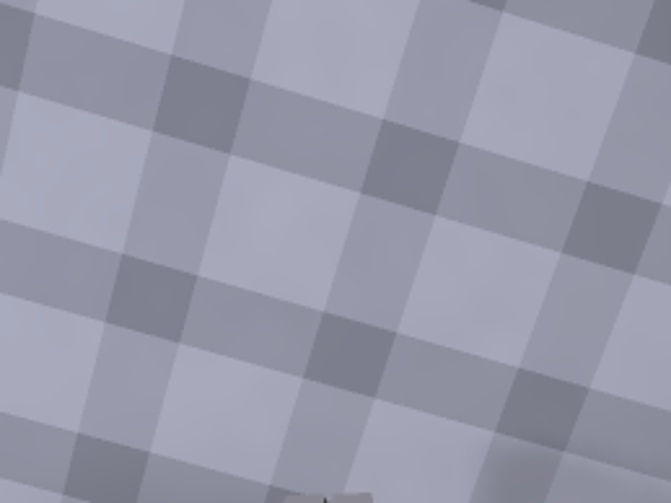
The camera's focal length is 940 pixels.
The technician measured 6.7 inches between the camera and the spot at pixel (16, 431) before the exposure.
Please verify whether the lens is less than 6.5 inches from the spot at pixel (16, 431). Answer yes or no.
No.
